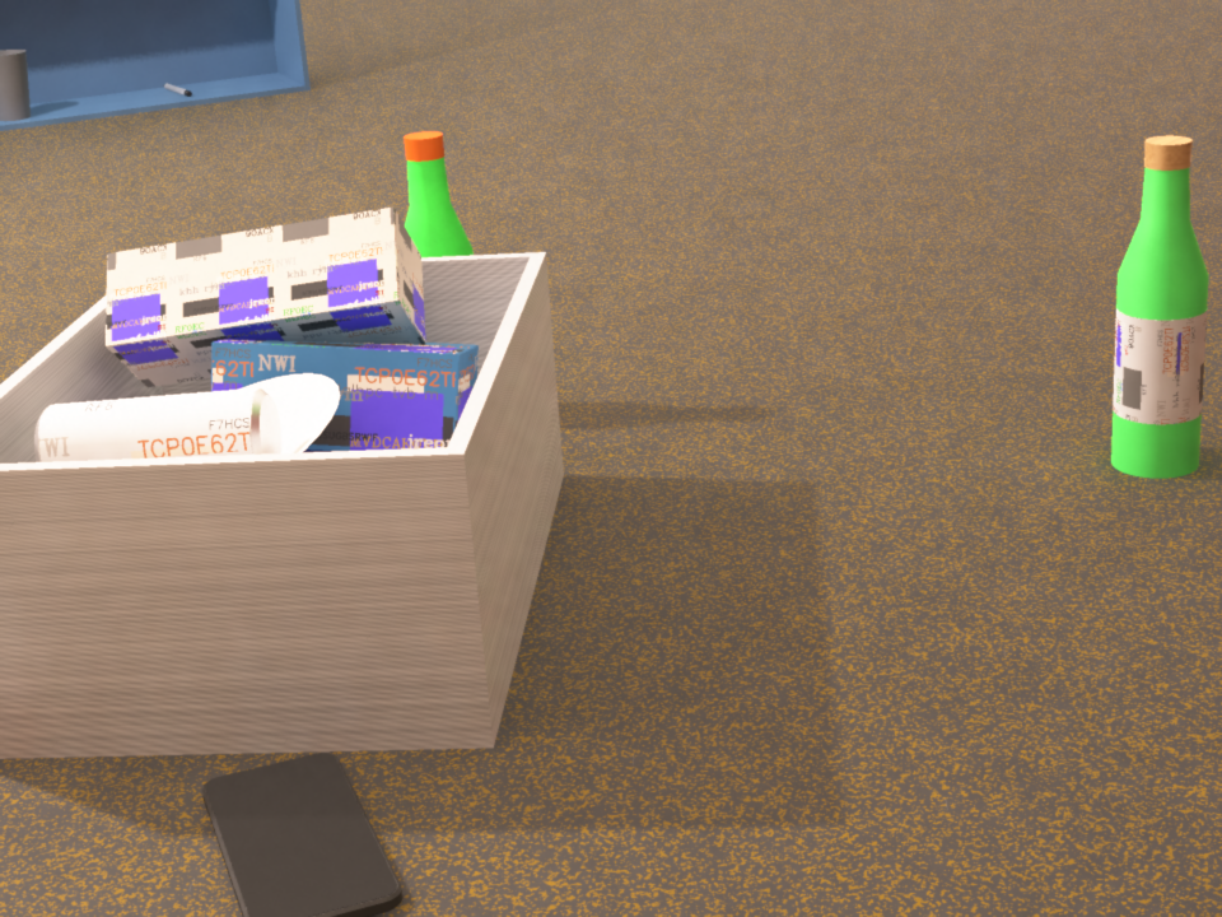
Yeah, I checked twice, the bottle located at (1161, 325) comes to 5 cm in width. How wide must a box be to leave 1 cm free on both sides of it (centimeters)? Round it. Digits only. 7
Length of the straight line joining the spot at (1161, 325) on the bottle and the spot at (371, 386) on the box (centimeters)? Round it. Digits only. 46
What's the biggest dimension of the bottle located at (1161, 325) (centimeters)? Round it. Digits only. 20
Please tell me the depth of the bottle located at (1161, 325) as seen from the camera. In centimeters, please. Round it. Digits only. 106
